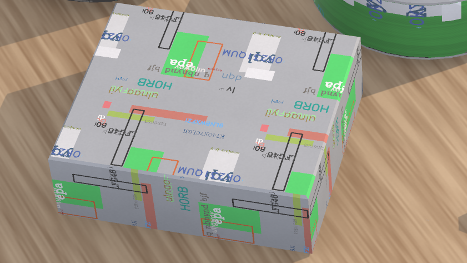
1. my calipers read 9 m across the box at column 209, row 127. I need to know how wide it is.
I think there's been a mix-up: it looks like 9 cm, not 9 m.
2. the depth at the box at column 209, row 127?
73.3 cm
